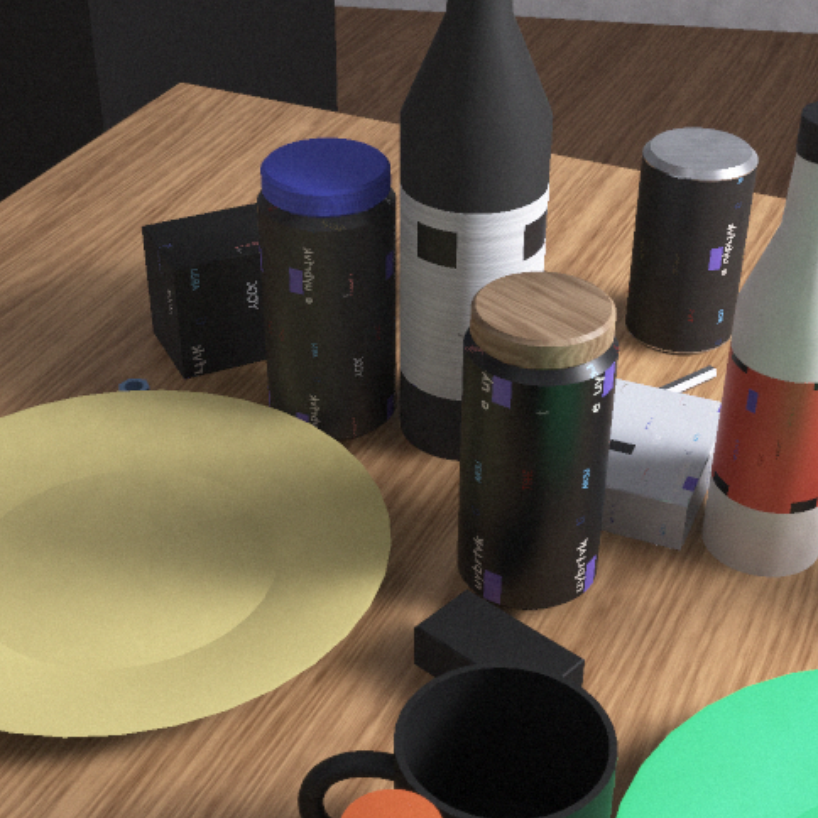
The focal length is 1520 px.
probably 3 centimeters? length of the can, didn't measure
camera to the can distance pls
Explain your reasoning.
Actual size ≈ 13.3 cm
Opposite edges: (672, 354), (704, 128)
Size in the image = √((704 - 672)² + (354 - 128)²) = 228 px
Distance = focal length · actual size / size in the image = 1520 · 13.3 / 228 = 88.7 cm
